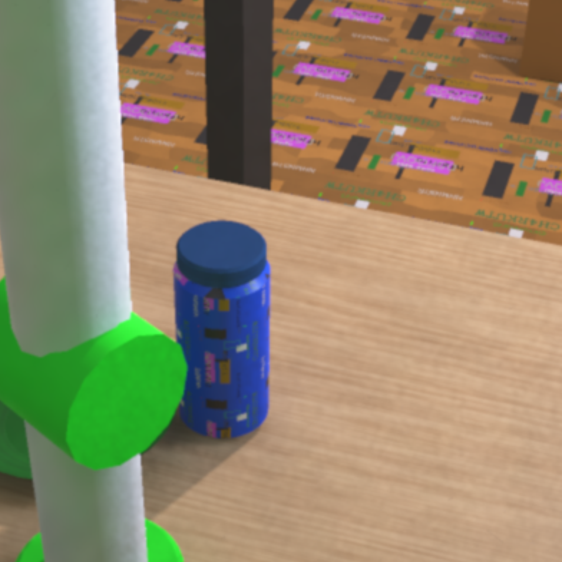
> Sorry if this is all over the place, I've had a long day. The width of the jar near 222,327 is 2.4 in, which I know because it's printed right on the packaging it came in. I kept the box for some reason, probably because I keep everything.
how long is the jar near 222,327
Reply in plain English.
The overall length of the jar near 222,327 works out to 5.9 in.
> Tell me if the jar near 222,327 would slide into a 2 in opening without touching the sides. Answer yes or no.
No
